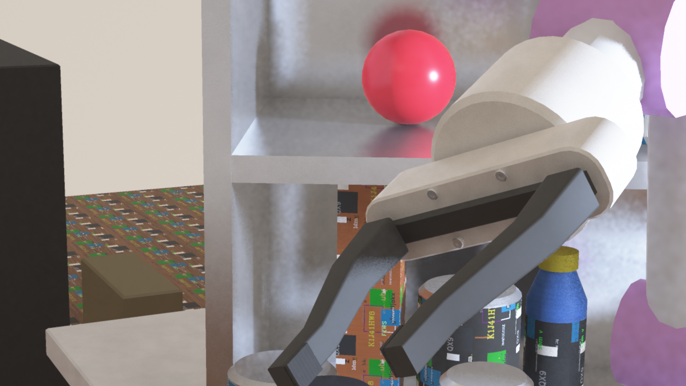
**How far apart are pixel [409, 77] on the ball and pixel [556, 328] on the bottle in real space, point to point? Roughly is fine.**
Straight line: 9 in.

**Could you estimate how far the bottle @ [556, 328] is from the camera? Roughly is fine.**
That's 37 in.

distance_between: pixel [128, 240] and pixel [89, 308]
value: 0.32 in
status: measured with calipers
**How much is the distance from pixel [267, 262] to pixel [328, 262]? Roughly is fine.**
It comes to 2 in.

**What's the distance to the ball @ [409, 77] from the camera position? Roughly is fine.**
Looks like 34 in.

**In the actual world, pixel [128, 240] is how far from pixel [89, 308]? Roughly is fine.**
It looks closer to 90 in, so I'd double-check that 0.32 in.

